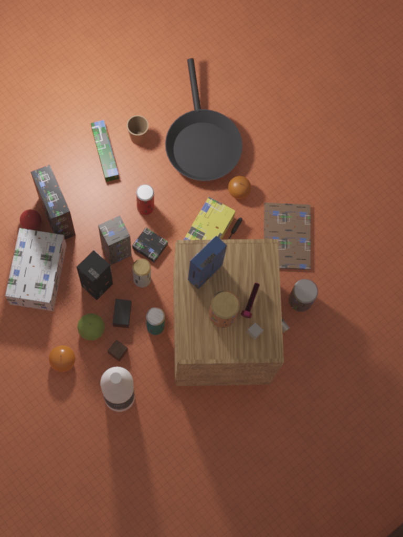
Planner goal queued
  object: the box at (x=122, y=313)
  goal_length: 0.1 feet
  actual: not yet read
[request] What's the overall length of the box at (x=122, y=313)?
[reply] 0.3 feet
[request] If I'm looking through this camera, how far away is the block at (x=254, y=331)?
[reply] 8.6 feet
